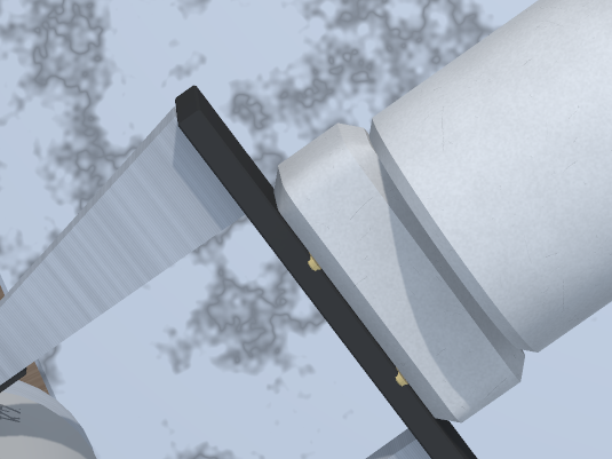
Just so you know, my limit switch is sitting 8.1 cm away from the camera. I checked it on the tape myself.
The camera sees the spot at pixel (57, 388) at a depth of 100 cm.
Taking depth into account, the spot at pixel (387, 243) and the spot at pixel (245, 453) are 39 cm apart.
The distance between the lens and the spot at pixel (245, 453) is 99 cm.
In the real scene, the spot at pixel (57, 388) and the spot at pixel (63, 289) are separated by 39 cm, point to point.
